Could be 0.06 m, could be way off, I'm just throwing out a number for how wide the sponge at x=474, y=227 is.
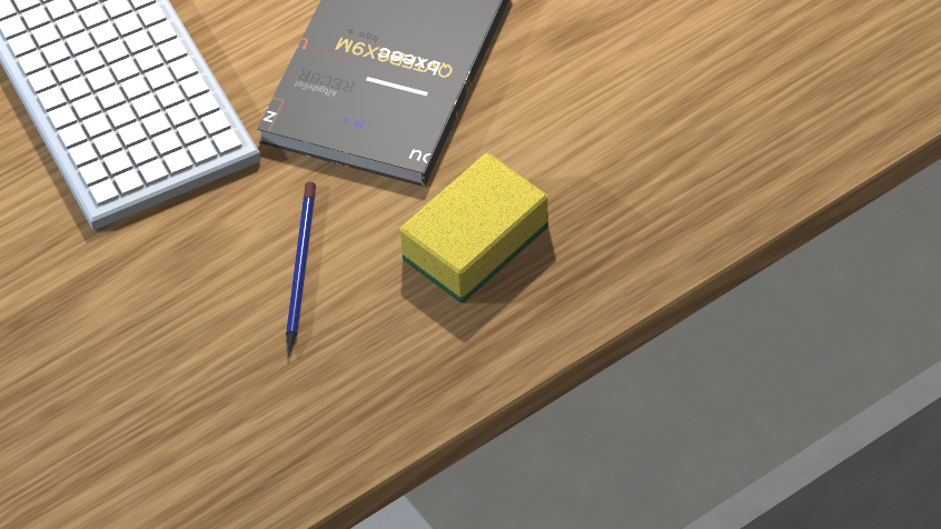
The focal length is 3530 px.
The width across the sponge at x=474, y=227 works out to 0.07 m.
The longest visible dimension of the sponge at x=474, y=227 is 0.1 m.
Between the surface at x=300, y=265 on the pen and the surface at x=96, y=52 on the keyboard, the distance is 0.24 m.
